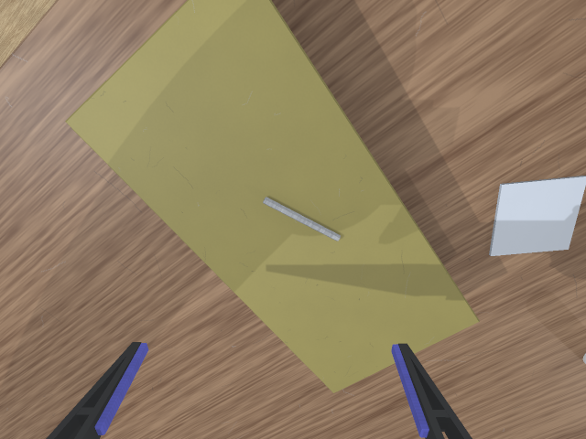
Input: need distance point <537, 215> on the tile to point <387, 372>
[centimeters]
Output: 17.8 centimetres
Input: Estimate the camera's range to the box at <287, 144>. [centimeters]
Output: 15 centimetres
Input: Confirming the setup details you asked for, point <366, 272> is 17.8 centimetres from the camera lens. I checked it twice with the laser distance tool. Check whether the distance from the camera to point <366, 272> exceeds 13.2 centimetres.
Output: yes
